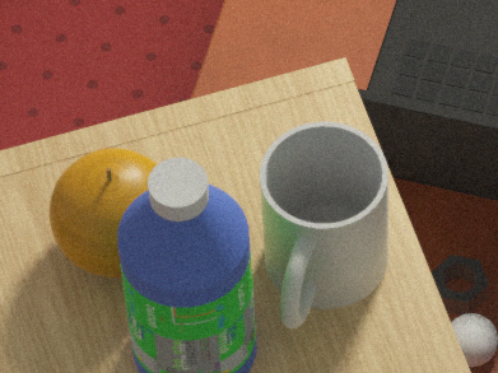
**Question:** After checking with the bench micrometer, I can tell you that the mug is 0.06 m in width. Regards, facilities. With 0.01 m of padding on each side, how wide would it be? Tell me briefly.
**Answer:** Going by the figure you gave, it's 0.08 m.

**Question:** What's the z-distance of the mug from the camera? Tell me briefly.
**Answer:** The depth of the mug is 1.6 m.

